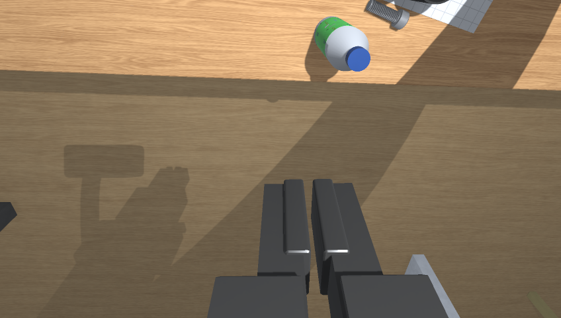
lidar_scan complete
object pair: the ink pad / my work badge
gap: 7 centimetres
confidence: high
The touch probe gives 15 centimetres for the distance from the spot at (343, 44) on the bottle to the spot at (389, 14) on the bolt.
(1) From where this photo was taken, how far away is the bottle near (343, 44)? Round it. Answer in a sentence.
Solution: It's 35 centimetres away.
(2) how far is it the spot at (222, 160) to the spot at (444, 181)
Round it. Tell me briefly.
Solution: Straight line: 120 centimetres.
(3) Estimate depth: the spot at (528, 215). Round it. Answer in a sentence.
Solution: It's 180 centimetres away.
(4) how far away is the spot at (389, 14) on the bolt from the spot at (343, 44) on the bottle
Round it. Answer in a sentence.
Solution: I get 15 centimetres.
